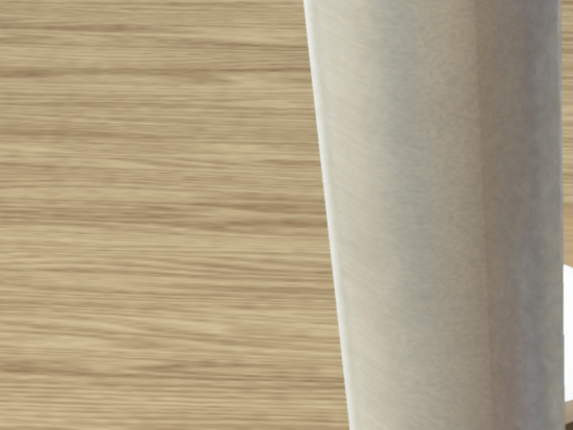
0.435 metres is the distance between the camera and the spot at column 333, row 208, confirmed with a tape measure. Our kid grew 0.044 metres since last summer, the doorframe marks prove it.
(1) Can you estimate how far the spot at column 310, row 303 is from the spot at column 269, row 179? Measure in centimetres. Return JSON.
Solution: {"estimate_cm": 25.9}
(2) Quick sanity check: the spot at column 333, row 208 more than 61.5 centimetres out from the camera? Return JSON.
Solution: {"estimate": false}
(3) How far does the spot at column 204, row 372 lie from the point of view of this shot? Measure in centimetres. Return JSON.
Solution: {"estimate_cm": 216.2}
